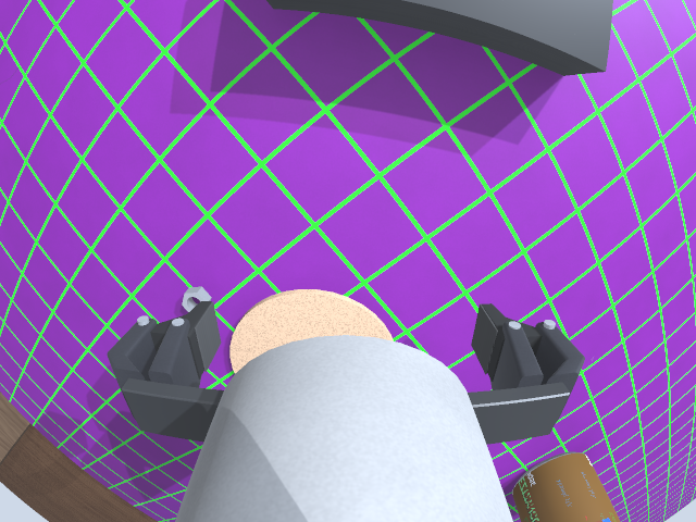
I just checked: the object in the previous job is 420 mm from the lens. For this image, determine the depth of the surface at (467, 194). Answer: About 149 mm
